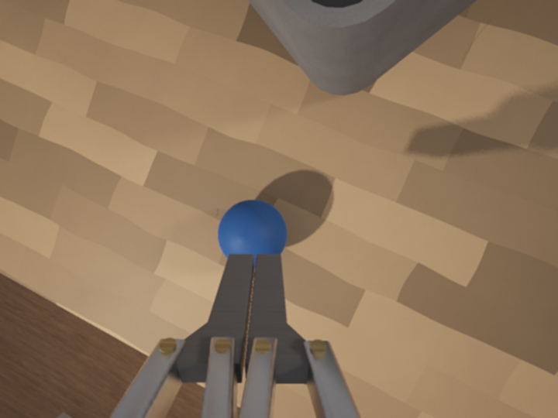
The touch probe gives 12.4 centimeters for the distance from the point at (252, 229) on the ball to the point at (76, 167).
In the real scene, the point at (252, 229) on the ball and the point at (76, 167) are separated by 12.4 centimeters, point to point.
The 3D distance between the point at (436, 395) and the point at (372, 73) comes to 15.4 centimeters.
